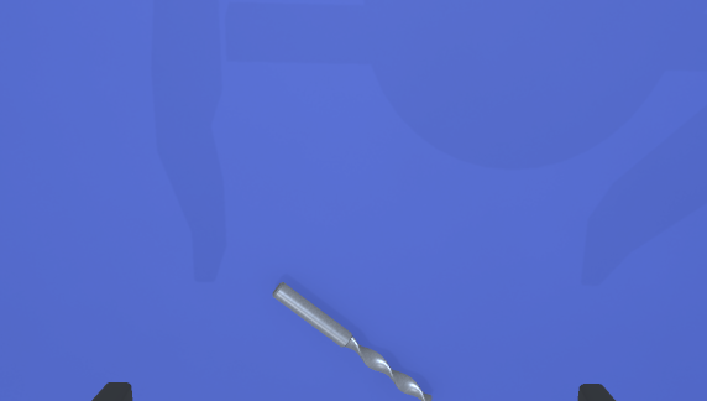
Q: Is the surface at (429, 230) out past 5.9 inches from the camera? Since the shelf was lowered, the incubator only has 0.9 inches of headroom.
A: Yes
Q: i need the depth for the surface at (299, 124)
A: 6.9 inches
